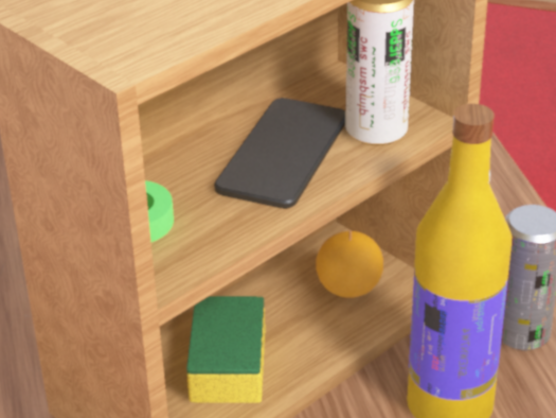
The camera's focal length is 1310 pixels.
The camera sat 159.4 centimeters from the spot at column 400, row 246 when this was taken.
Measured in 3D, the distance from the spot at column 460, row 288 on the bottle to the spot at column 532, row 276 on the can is 17.8 centimeters.
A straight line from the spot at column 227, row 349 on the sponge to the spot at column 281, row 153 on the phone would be 22.2 centimeters long.
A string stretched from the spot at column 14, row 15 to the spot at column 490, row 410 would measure 65.9 centimeters.
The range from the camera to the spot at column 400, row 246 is 159.4 centimeters.
